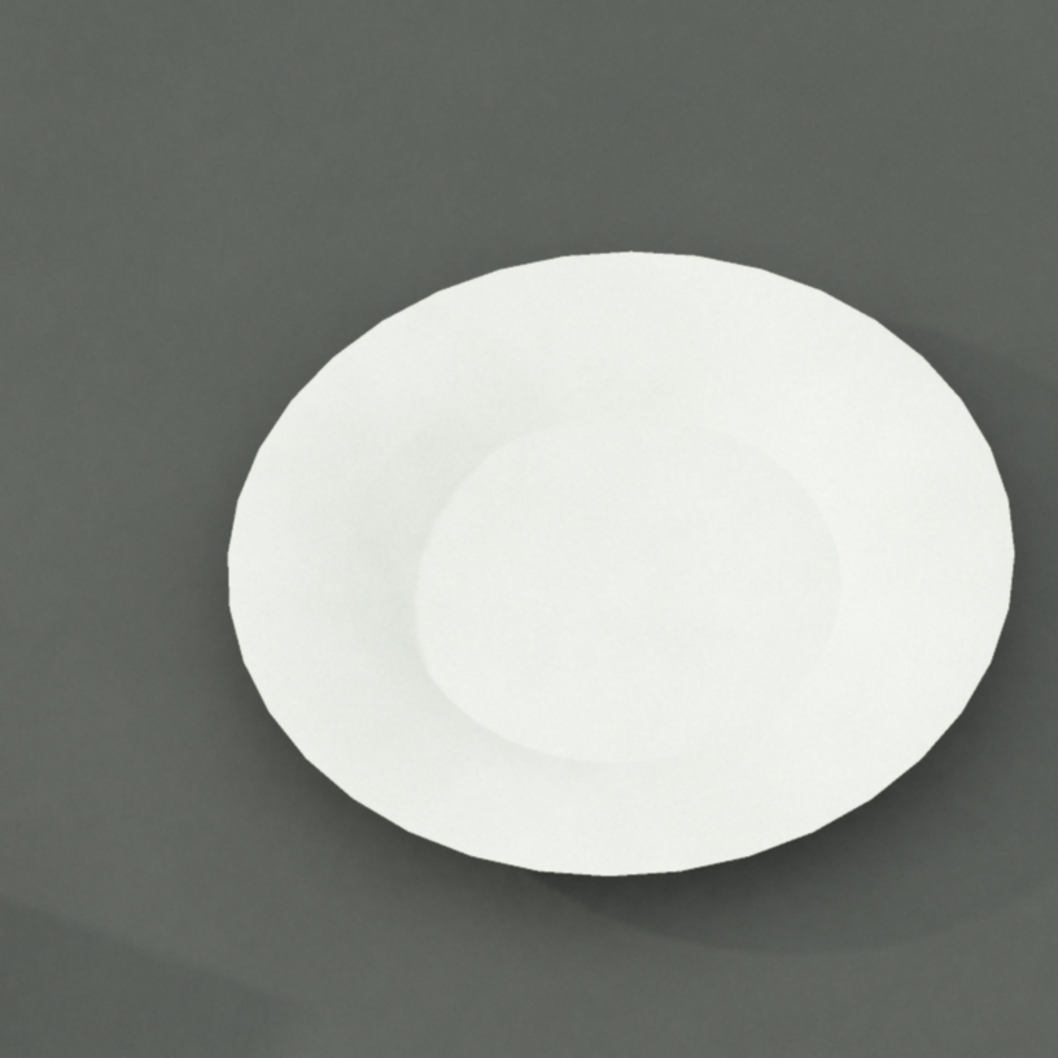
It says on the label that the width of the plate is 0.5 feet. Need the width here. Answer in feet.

0.5 feet

